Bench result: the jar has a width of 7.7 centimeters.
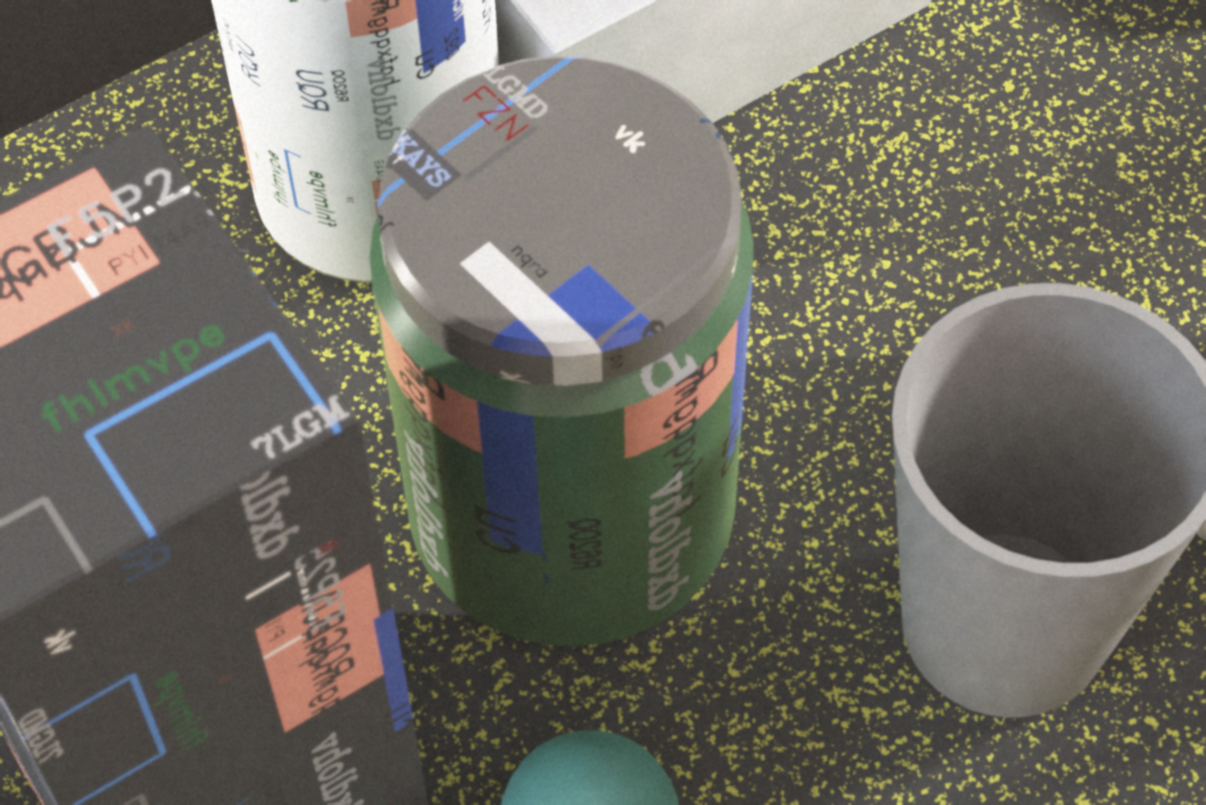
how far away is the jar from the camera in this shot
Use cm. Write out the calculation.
Actual span = 7.7 cm (your figure)
Edge pixels: (387, 378), (748, 322)
Span in the image = sqrt((748 - 387)^2 + (378 - 322)^2) = 365 px
Focal length: about 2600 px
Depth = focal length * actual span / span in the image = 2600 * 7.7 / 365 = 54.8 cm
